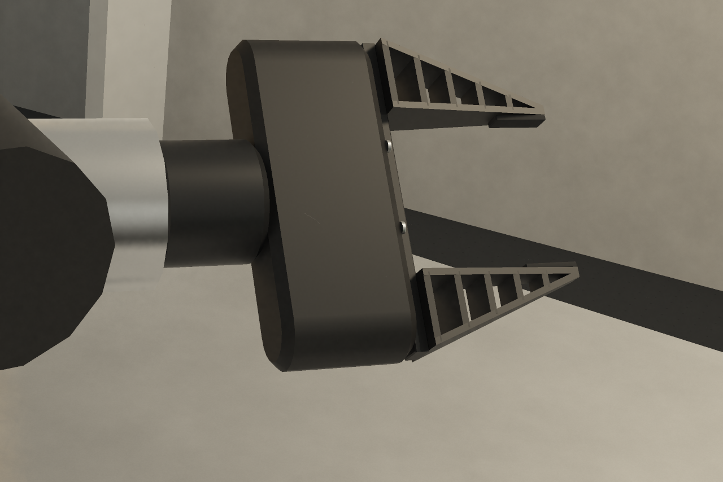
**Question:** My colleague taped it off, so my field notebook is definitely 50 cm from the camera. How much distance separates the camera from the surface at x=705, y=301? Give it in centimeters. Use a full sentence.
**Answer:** The range from the camera to the surface at x=705, y=301 is 251 cm.

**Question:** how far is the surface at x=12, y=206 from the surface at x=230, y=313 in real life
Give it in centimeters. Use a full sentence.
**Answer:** A string stretched from the surface at x=230, y=313 to the surface at x=12, y=206 would measure 45 cm.

